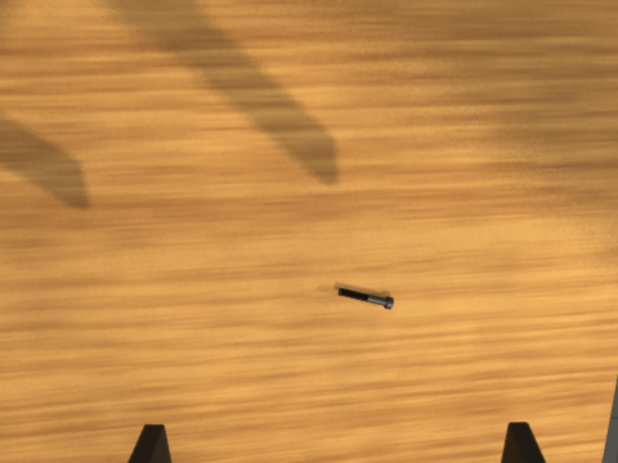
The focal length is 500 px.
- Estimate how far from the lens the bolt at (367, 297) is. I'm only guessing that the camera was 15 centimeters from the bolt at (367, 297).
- About 18 centimeters from the camera.
